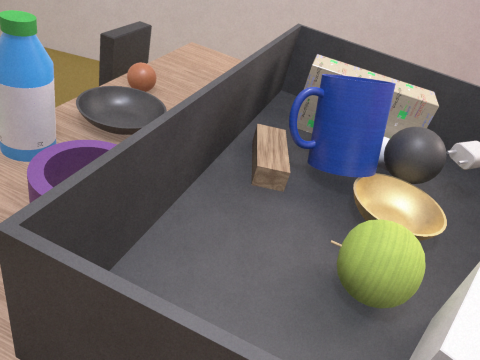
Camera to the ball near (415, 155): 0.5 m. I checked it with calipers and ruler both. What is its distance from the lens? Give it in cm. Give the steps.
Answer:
Depth = 50.0 cm (your figure)
No estimate is needed, so the answer is 50.0 cm.
